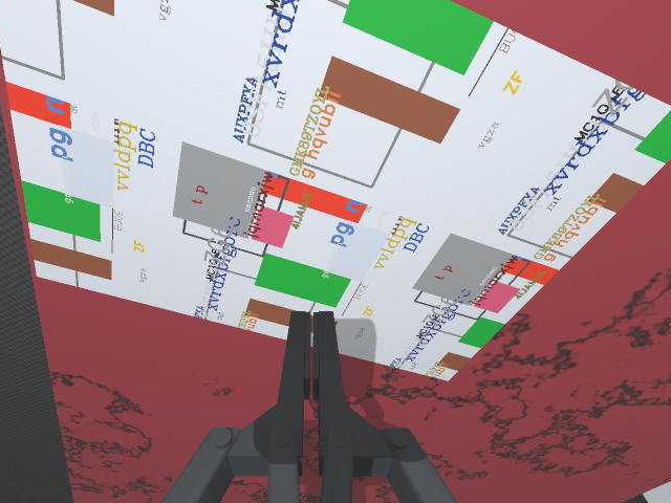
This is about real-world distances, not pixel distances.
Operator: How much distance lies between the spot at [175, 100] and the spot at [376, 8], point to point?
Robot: ~0.092 m
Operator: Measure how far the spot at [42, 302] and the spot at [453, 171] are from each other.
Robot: ~0.269 m
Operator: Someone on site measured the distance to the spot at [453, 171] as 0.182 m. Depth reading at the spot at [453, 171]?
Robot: 0.182 m
